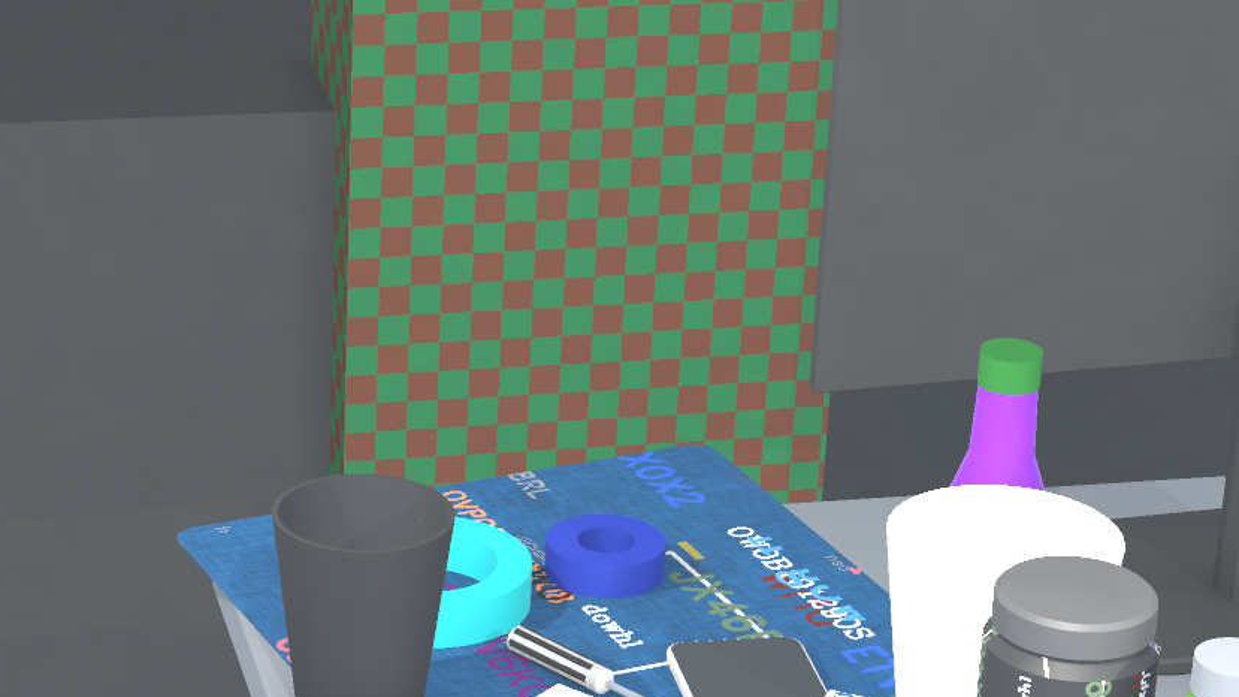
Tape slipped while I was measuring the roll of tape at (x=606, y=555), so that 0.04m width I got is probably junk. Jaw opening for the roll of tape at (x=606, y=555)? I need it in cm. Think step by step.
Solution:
Depth ~ 220.0 cm
Edges: (546, 556), (664, 556)
Apparent size = 664 - 546 = 118 px
Focal length ~ 4070 px
True size = depth * apparent size / focal length = 220.0 * 118 / 4070 = 6.4 cm
